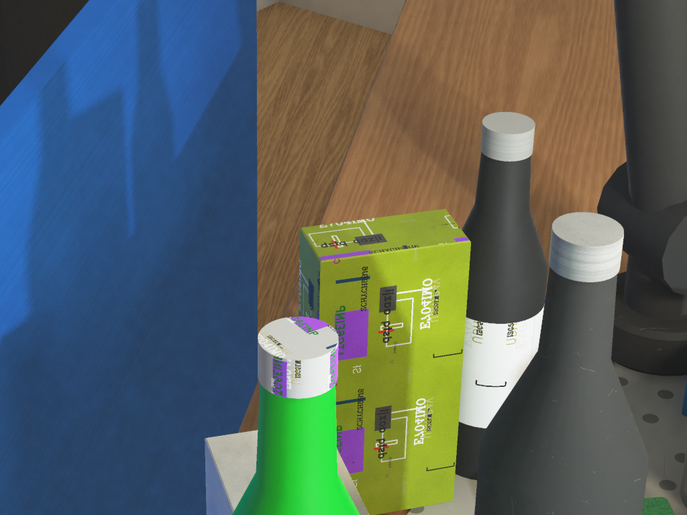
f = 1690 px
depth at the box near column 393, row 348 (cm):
95.7
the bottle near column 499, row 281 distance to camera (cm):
97.8
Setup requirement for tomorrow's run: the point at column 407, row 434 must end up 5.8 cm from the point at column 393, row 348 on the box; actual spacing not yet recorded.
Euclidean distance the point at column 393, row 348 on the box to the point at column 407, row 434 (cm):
6.3
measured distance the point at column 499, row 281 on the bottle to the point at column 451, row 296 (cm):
4
